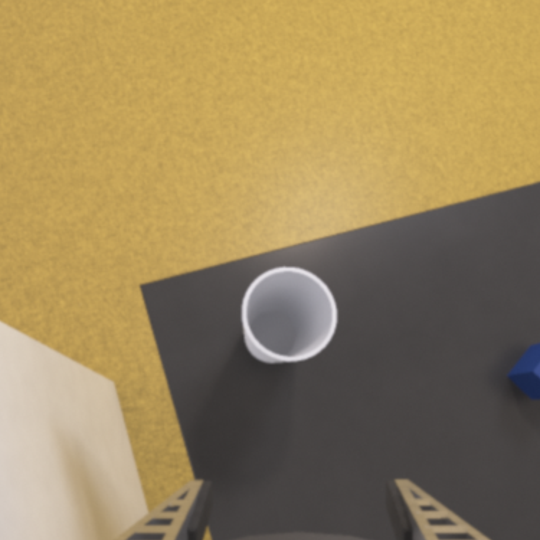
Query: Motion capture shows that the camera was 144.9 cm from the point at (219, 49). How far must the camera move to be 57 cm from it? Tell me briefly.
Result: It works out to 87.9 cm.
